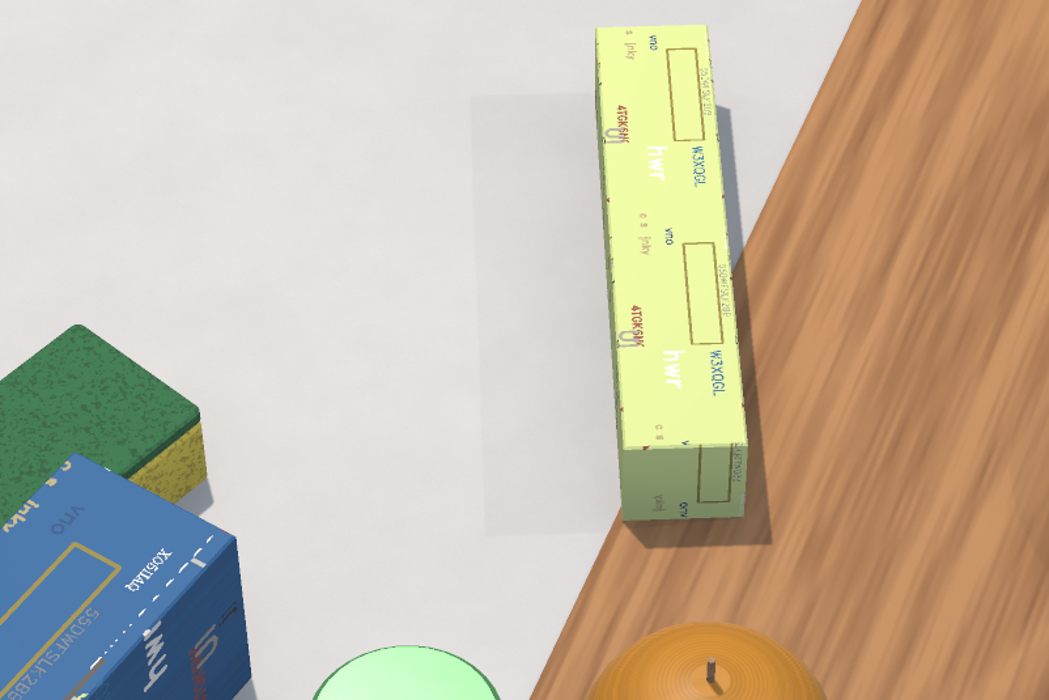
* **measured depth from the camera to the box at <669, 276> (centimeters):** 126
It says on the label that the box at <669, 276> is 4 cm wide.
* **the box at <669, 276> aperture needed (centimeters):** 4
